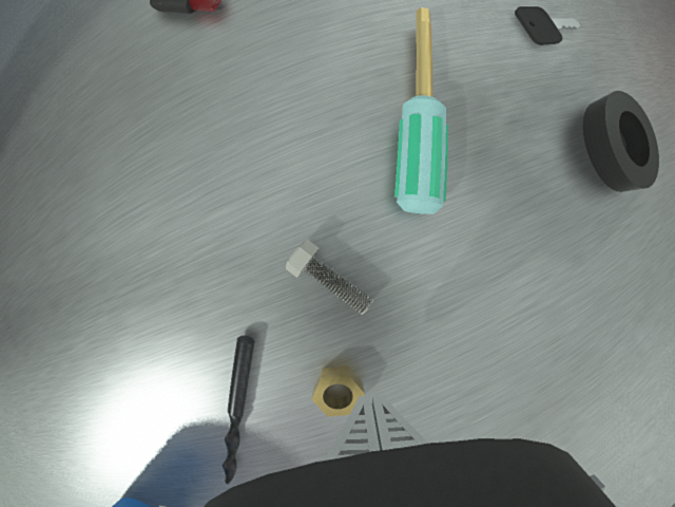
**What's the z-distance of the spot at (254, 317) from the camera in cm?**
about 12.6 cm

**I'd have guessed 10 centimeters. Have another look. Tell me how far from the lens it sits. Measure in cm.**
about 12.6 cm

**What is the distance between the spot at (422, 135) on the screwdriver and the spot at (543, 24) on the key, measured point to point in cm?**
about 12.7 cm

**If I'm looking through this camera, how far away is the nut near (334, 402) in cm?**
about 12.3 cm

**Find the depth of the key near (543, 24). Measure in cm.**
about 11.4 cm

